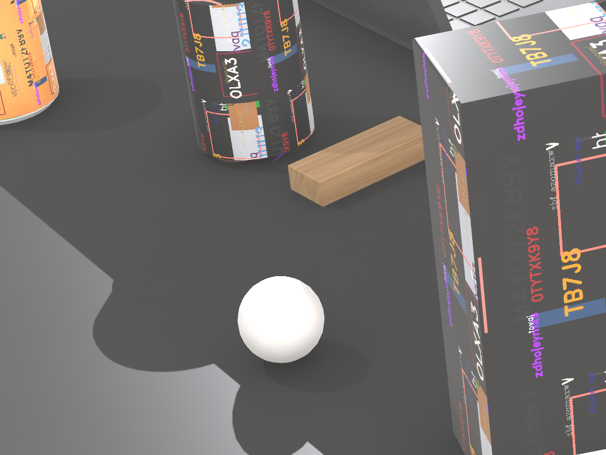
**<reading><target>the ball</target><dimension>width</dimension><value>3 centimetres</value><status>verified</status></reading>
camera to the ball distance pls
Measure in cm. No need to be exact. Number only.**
63

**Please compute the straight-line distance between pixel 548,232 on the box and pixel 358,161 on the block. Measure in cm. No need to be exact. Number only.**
24

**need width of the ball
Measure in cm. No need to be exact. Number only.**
3

